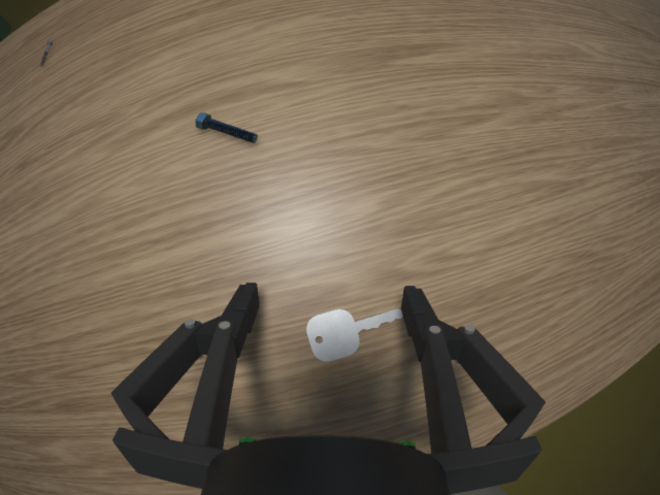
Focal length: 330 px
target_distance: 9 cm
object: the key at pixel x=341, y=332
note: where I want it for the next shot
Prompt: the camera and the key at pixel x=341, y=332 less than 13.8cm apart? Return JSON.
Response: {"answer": false}

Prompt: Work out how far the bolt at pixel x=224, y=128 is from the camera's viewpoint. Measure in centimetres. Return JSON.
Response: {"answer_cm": 17.6}

